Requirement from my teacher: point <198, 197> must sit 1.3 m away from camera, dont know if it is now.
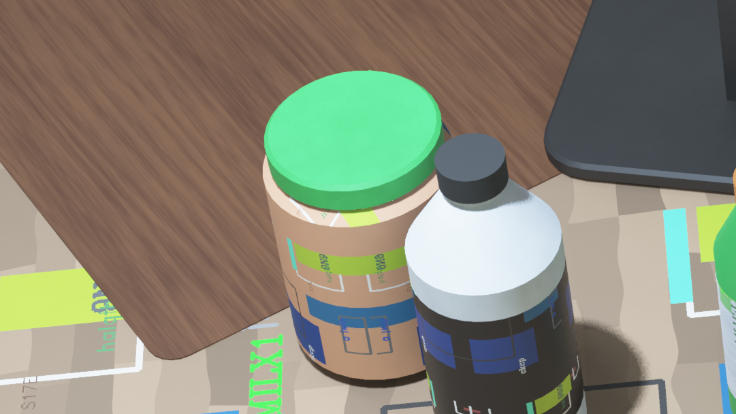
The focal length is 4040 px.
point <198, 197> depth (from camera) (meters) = 1.9
